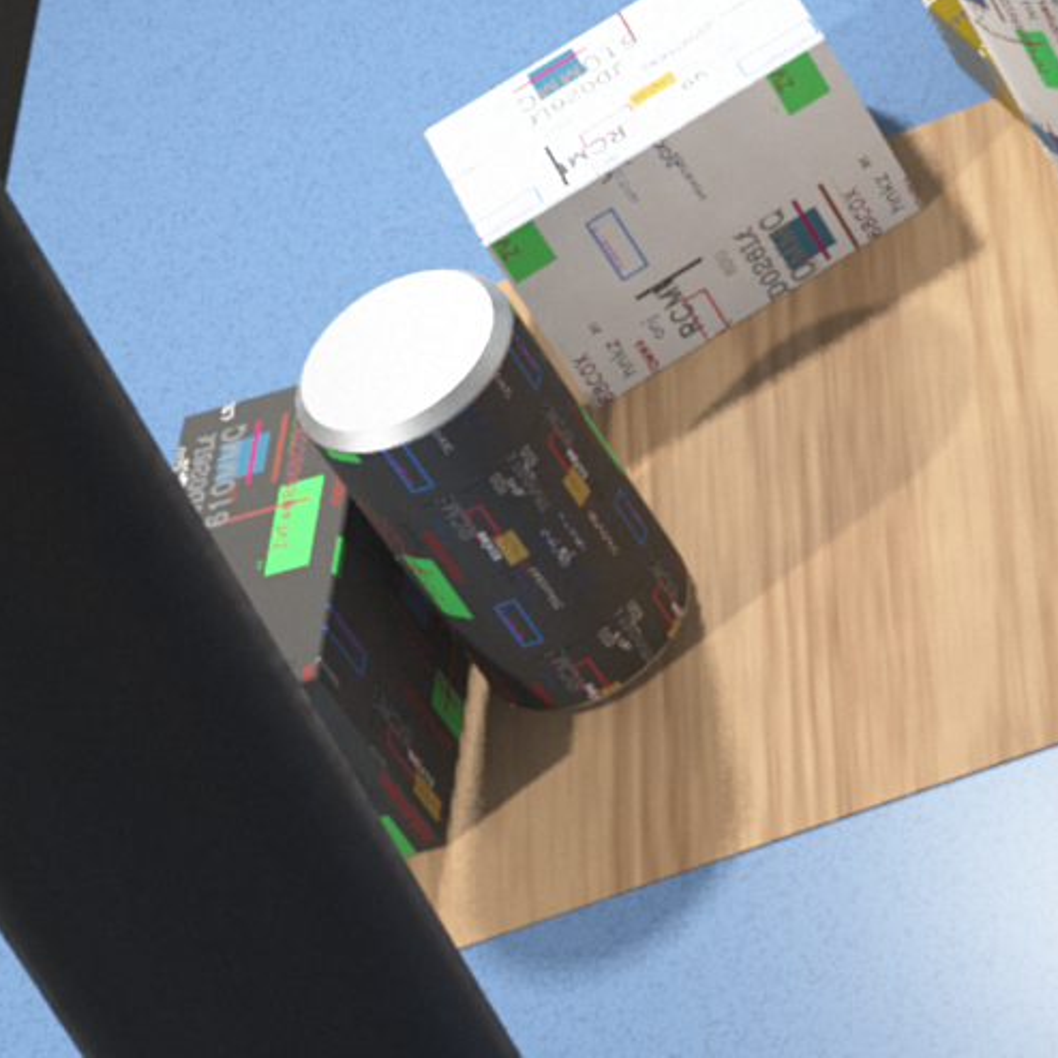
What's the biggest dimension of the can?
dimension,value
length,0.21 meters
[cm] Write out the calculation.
True size ≈ 21.0 cm (from the question)
Answer: 21.0 cm
